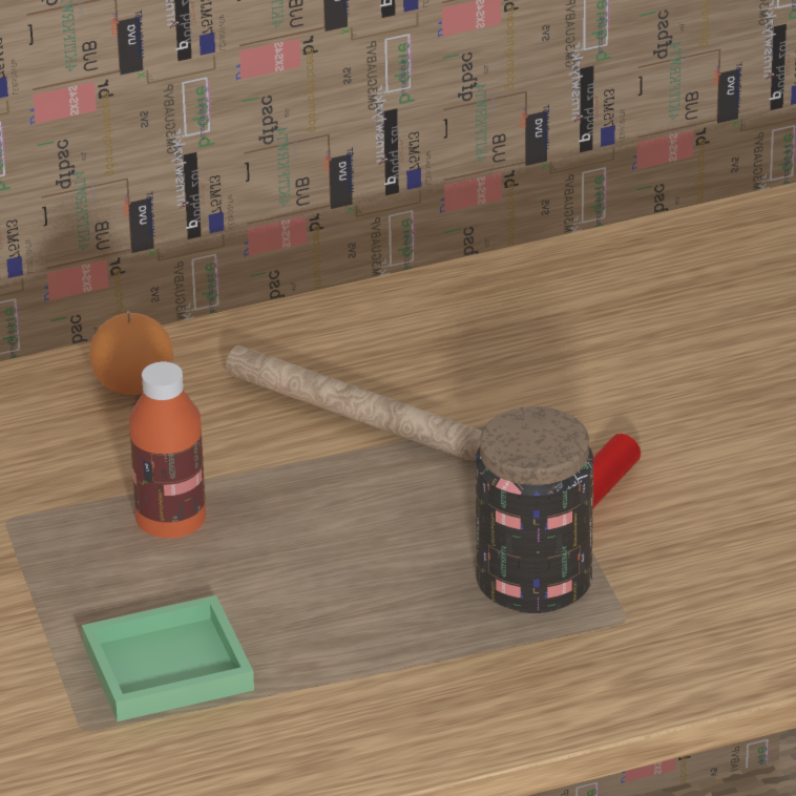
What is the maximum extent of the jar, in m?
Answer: 0.15m
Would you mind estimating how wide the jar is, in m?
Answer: 0.08m
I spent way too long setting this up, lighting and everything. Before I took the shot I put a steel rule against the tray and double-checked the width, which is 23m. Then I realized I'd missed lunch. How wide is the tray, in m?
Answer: That 23m doesn't fit this picture. I'd estimate 0.11m.
